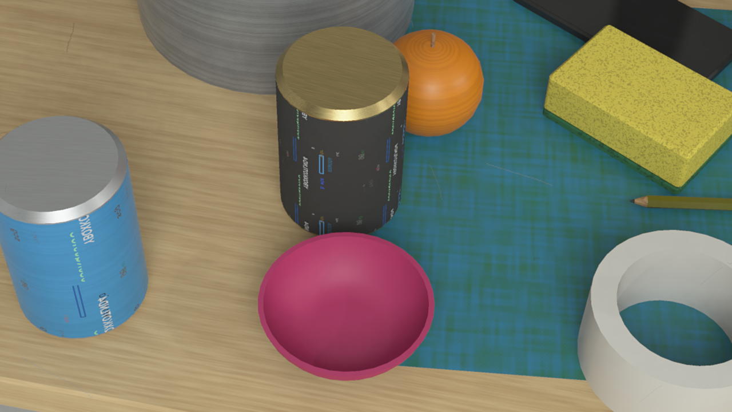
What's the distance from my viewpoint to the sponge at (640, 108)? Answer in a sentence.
I'd estimate 789 millimeters.
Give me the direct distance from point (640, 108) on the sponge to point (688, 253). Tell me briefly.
121 millimeters
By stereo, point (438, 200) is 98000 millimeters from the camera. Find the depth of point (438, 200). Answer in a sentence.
I think there's been a mix-up: it looks like 785 millimeters, not 98000 millimeters.
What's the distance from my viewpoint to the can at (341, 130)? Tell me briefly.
Roughly 686 millimeters from the viewpoint.
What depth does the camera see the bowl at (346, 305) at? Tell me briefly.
Looks like 728 millimeters.
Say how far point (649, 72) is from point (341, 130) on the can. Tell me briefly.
About 234 millimeters.
